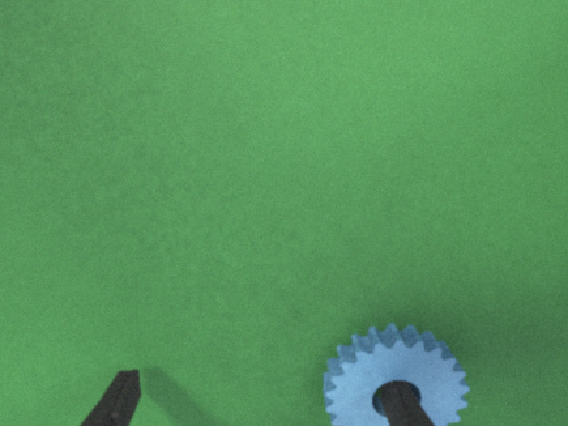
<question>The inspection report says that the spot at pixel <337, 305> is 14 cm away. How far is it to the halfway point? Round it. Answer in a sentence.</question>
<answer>That would be 7 cm.</answer>
